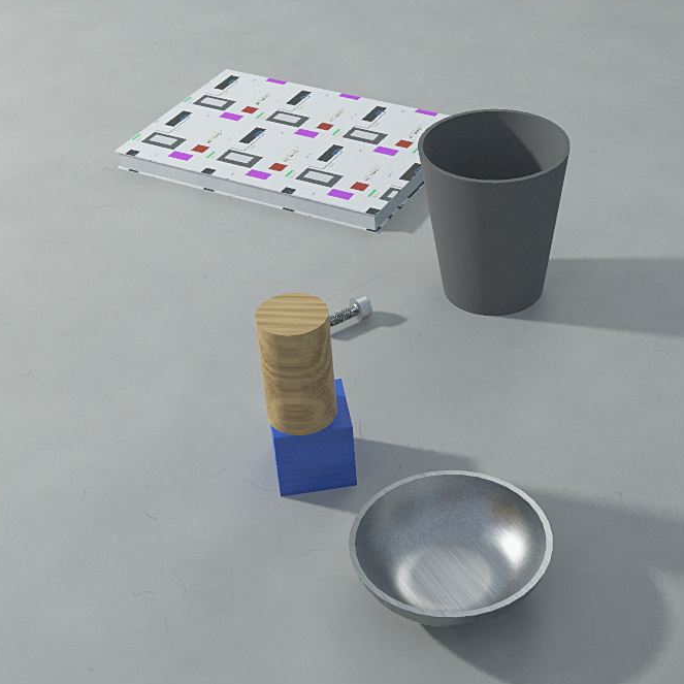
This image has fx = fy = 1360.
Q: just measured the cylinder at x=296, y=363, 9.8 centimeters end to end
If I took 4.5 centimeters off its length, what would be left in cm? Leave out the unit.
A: 5.3
